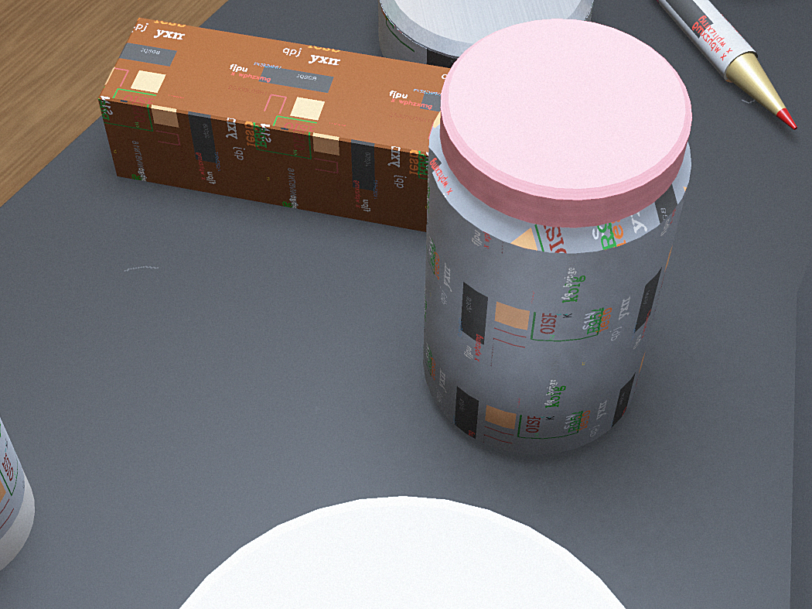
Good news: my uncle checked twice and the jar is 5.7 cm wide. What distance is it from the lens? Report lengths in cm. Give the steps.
Real span = 5.7 cm (as stated)
Edge pixels: (427, 206), (666, 266)
Apparent span = √((666 - 427)² + (266 - 206)²) = 246 px
Focal length ≈ 1370 px
Distance from the camera = focal length · real span / apparent span = 1370 · 5.7 / 246 = 31.7 cm
